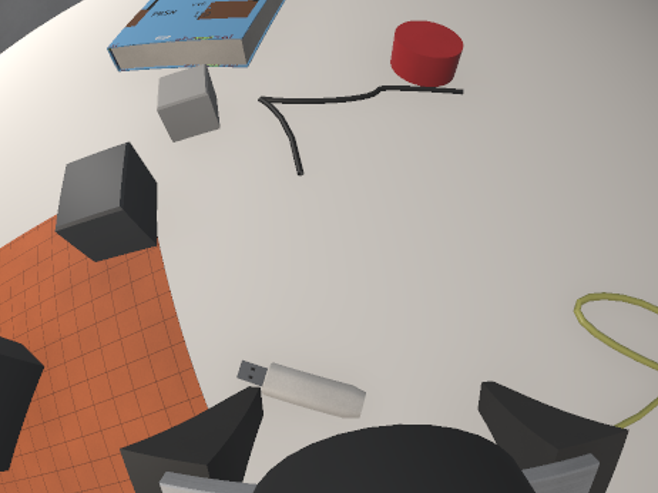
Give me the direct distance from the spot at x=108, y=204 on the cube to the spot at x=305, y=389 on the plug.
About 12 cm, straight-line.
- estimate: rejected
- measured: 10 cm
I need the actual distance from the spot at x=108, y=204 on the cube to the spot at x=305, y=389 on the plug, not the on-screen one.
Straight line: 10 cm.
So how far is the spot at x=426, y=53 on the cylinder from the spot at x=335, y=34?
Straight line: 7 cm.
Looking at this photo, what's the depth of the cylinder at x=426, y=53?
It's 18 cm away.
